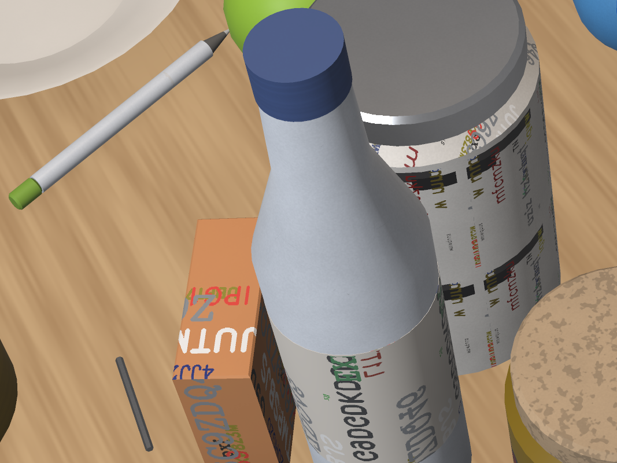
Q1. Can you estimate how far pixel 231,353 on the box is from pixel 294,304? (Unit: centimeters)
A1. 7.5

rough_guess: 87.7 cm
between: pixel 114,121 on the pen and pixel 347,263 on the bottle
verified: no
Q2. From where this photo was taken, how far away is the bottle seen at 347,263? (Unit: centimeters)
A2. 60

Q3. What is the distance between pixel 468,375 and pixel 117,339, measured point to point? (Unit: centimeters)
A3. 14.8

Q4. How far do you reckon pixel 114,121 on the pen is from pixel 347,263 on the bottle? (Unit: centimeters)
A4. 28.4

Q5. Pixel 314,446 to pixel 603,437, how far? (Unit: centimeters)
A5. 12.2

